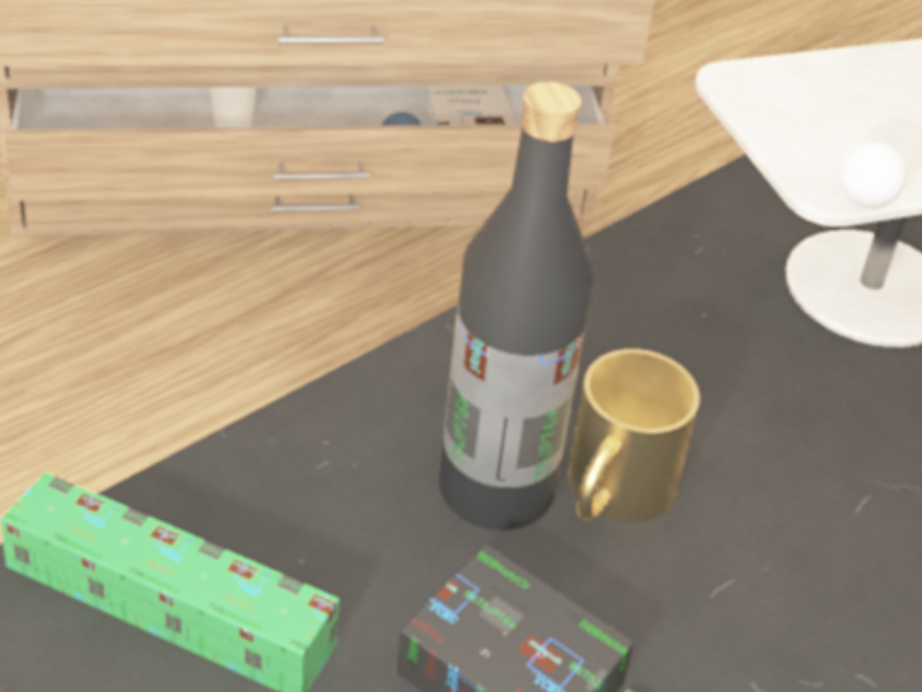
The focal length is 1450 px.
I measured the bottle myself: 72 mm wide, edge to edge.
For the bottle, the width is 72 mm.
